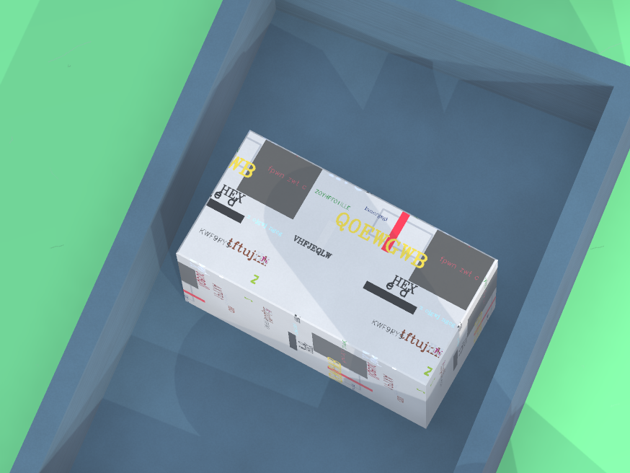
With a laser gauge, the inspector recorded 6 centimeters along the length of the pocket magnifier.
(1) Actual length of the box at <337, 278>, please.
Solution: approx. 15 centimeters
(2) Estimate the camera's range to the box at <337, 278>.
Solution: approx. 182 centimeters
